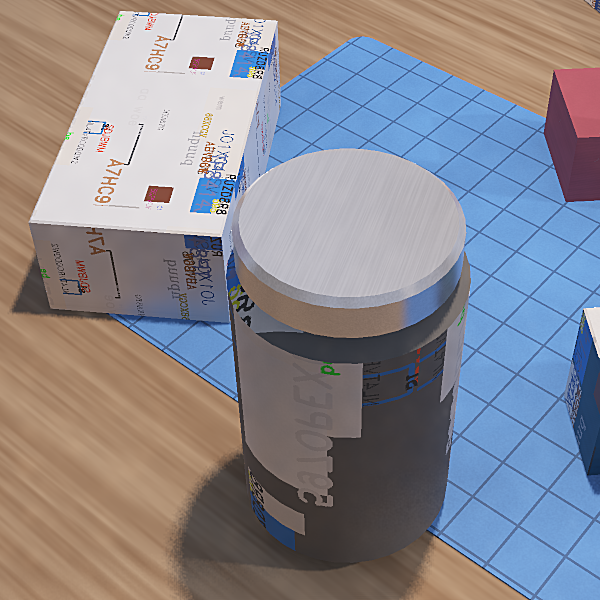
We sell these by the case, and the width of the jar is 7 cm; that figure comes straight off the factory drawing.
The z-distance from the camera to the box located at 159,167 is 47.8 cm.
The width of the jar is 7 cm.
